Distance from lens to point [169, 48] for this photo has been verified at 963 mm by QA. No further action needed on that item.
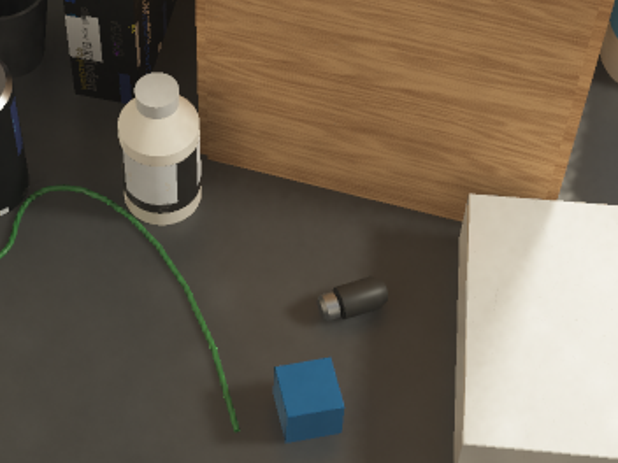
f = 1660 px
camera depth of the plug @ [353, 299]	854 mm.
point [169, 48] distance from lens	963 mm.
